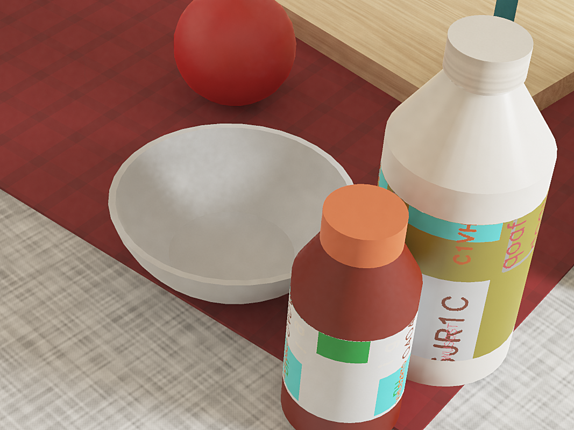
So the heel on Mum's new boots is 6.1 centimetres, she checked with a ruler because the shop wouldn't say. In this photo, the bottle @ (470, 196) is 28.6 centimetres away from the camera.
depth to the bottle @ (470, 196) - 28.6 centimetres
